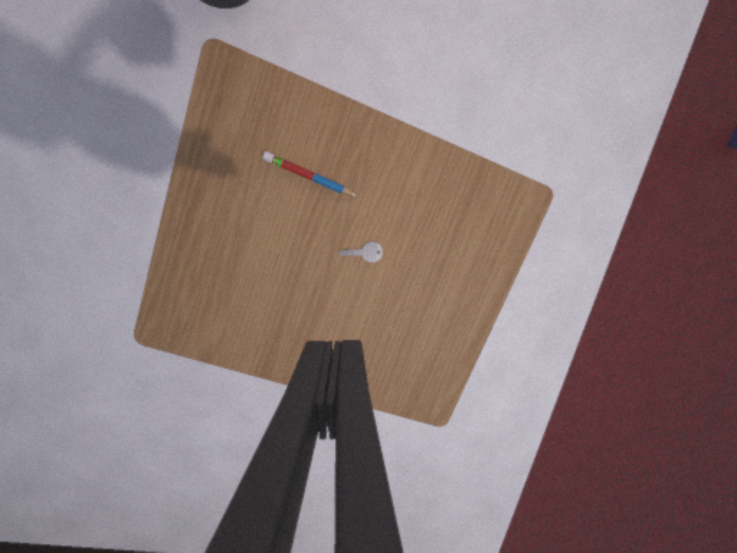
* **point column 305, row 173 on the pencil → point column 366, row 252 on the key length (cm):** 10.9
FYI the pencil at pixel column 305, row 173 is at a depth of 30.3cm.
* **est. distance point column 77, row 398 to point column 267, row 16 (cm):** 48.4
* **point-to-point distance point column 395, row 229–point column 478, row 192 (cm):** 10.8
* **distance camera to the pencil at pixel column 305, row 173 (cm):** 30.3
